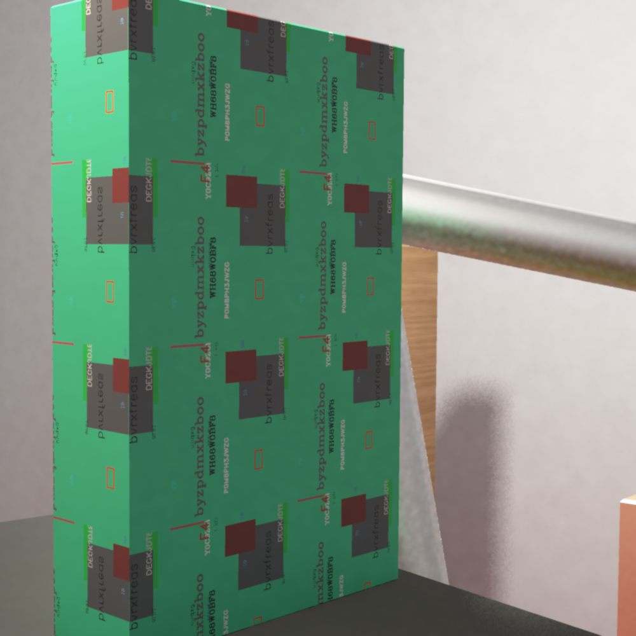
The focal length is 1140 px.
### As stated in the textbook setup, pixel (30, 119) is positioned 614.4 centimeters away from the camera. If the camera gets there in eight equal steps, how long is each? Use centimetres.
76.8 cm

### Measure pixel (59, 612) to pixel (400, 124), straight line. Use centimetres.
42.9 cm

